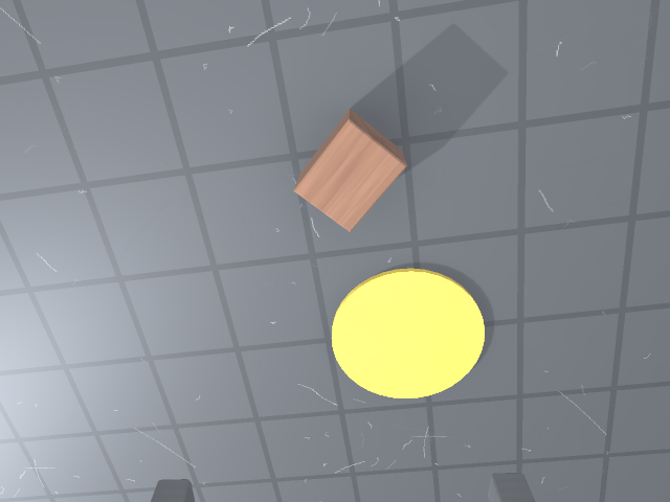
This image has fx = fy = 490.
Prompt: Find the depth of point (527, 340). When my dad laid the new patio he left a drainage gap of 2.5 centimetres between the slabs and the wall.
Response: roughly 29.5 centimetres

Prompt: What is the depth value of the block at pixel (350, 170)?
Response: roughly 22.2 centimetres

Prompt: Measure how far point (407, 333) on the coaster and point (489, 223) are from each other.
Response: roughly 8 centimetres

